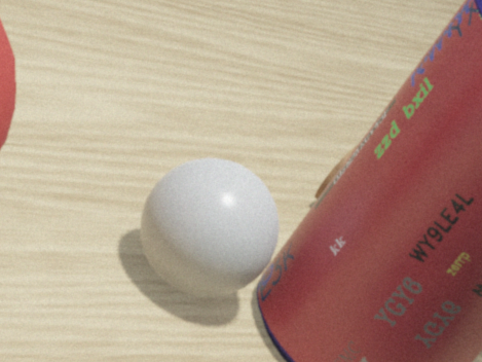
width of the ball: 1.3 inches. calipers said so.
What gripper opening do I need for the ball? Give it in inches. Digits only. 1.3
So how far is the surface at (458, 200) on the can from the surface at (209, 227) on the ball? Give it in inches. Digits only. 2.3
